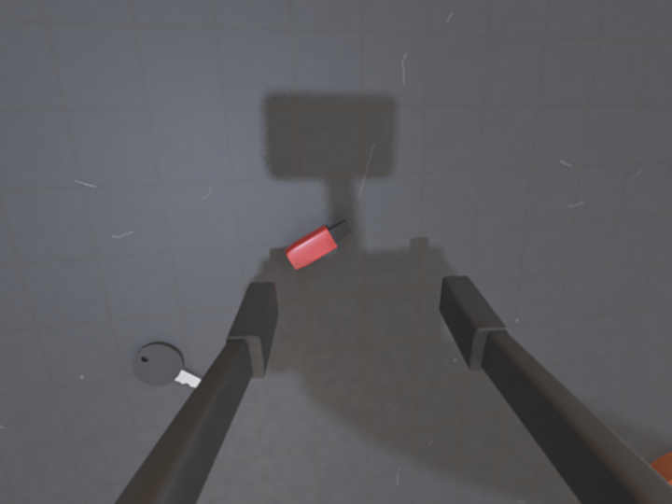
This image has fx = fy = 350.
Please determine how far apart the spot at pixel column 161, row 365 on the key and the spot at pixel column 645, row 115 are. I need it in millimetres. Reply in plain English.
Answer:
Just about 347 mm.
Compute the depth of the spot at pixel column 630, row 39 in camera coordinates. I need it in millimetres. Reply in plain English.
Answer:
Roughly 215 mm.
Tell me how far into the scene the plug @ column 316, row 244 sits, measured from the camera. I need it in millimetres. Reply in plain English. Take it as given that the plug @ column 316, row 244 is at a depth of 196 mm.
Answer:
196 mm, going by the figure you gave.
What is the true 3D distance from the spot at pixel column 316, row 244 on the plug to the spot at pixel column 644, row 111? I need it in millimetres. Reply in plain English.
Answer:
Straight line: 234 mm.
